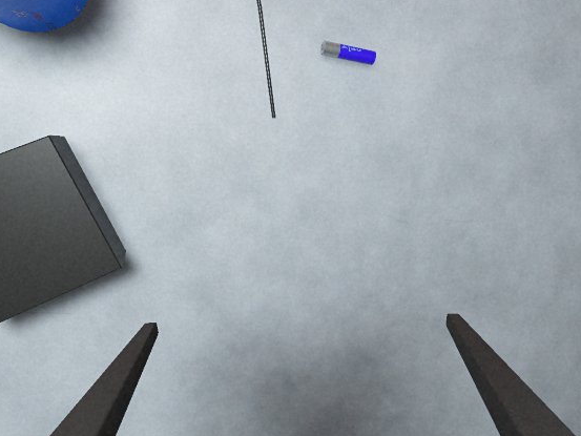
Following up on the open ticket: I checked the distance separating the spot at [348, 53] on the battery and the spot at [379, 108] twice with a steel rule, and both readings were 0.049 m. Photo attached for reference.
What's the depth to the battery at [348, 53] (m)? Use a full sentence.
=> Relative to the camera, the battery at [348, 53] sits at a depth of 0.303 m.
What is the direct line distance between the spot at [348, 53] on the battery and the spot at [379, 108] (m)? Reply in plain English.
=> Straight-line distance, the spot at [348, 53] on the battery to the spot at [379, 108]: 0.049 m.
